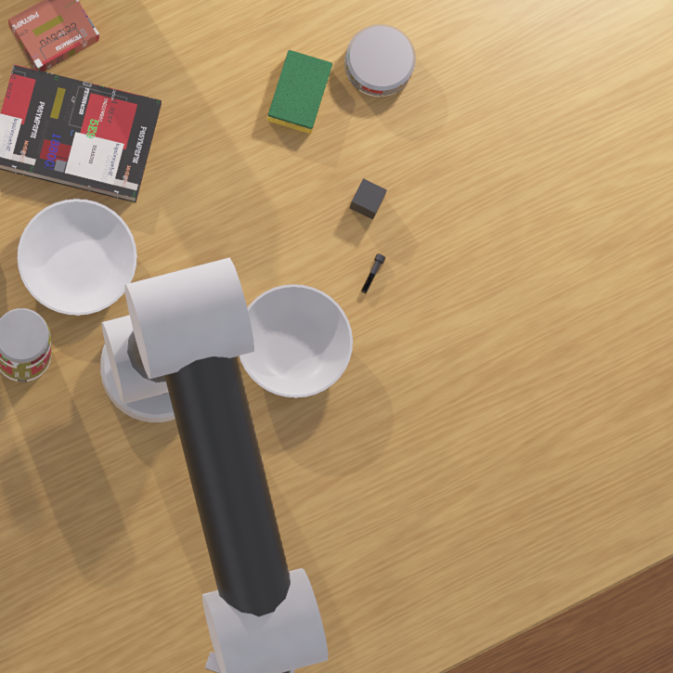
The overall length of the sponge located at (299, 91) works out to 0.1 m.
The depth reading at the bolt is 3.7 m.
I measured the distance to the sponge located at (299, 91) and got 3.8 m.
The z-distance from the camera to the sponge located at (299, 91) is 3.8 m.
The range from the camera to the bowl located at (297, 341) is 3.7 m.
